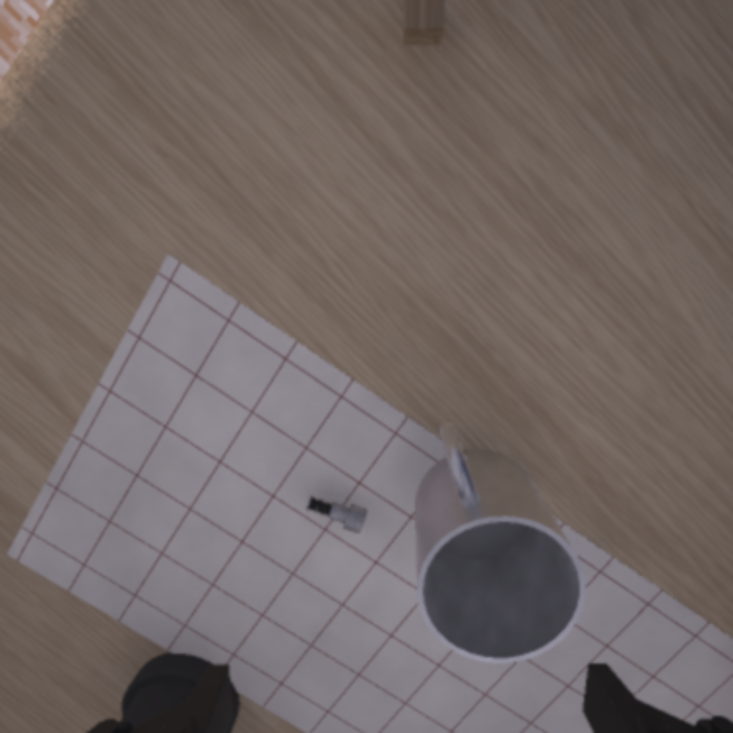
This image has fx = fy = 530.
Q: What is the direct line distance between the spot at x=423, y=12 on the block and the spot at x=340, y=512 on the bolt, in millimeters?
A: 299
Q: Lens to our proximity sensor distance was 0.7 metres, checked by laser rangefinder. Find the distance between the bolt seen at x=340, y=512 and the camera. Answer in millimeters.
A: 357
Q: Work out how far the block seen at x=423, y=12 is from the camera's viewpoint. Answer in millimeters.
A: 301
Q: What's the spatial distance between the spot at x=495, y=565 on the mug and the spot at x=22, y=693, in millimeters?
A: 411
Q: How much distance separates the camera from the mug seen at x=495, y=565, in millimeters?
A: 353
